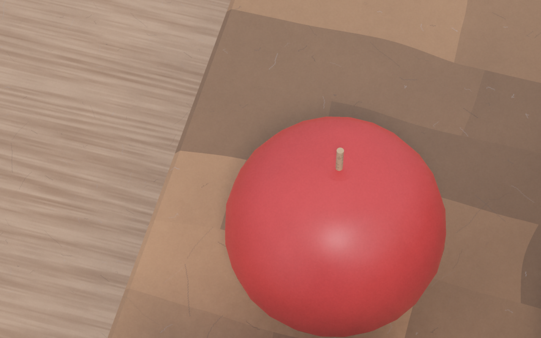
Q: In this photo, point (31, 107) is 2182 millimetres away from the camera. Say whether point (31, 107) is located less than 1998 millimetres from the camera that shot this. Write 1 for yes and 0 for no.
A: 0
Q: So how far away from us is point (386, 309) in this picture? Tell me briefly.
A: Measured from the camera, point (386, 309) is 1018 millimetres away.
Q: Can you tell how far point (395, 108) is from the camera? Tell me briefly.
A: Point (395, 108) has a depth from the camera of 1135 millimetres.
